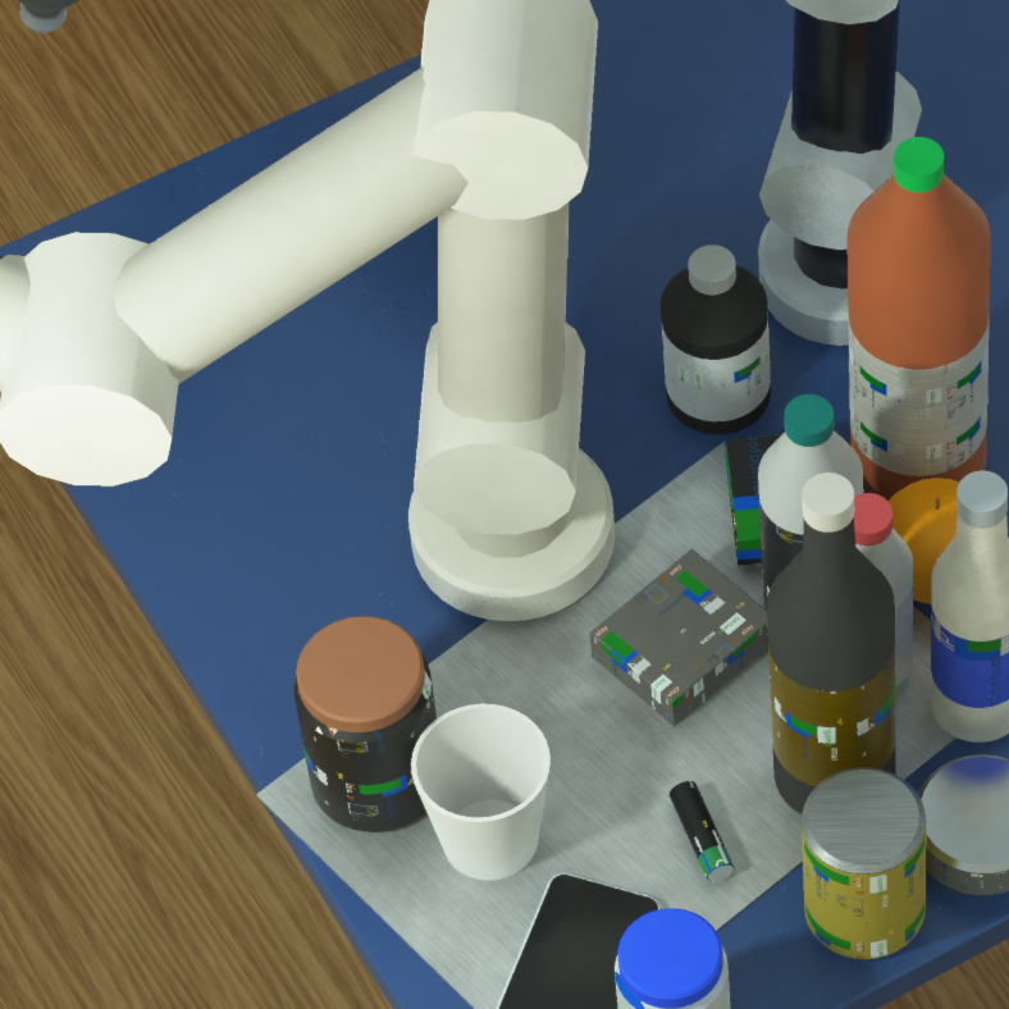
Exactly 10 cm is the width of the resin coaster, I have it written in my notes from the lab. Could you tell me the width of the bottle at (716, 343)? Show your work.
Depth ≈ 330.7 cm
Endpoints: (663, 342), (768, 337)
Apparent span = √((768 − 663)² + (342 − 337)²) = 105 px
Focal length ≈ 5180 px
True span = depth × apparent span ÷ focal length = 330.7 × 105 ÷ 5180 = 6.7 cm
